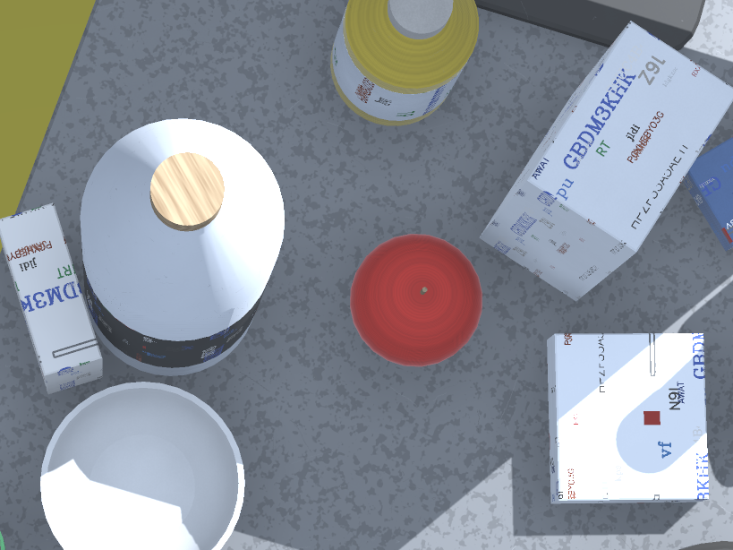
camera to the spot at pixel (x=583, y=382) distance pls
4.8 feet.
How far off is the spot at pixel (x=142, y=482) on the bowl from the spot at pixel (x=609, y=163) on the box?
1 foot.
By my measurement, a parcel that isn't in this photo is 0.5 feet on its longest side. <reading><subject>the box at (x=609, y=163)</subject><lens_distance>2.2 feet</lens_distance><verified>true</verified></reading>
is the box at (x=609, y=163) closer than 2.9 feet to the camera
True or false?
True.
